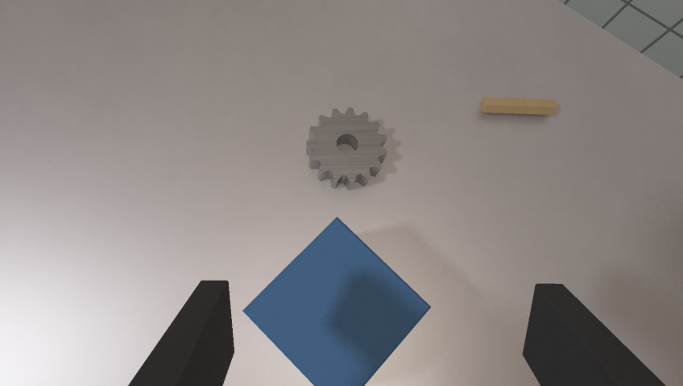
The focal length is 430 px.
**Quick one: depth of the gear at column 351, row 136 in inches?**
8in.

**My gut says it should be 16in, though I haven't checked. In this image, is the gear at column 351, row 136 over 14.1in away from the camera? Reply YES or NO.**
NO.

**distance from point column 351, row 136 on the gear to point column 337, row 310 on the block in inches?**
3.5in.

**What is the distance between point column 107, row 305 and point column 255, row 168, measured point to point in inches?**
3.4in.

